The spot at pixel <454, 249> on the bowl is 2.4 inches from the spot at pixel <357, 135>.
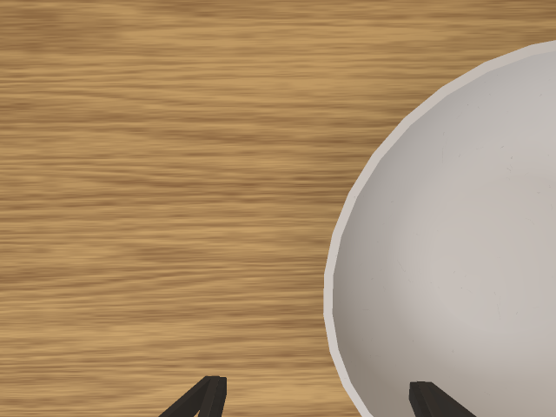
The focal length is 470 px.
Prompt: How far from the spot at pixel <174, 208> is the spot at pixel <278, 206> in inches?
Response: Taking depth into account, the spot at pixel <278, 206> and the spot at pixel <174, 208> are 1.7 inches apart.

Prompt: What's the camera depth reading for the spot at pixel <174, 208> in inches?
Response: Measured from the camera, the spot at pixel <174, 208> is 7.5 inches away.

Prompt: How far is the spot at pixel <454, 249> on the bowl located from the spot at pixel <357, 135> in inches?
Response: The direct distance between the spot at pixel <454, 249> on the bowl and the spot at pixel <357, 135> works out to 2.4 inches.

